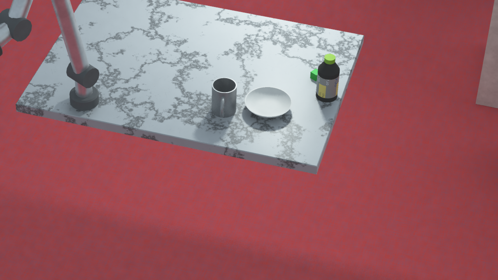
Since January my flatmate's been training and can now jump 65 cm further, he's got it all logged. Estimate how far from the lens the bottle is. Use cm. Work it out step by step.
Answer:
True size ≈ 5.8 cm
Endpoints: (317, 77), (338, 79)
Apparent size = sqrt((338 - 317)^2 + (79 - 77)^2) = 21 px
Focal length ≈ 1380 px
Depth = focal length * true size / apparent size = 1380 * 5.8 / 21 = 381.1 cm
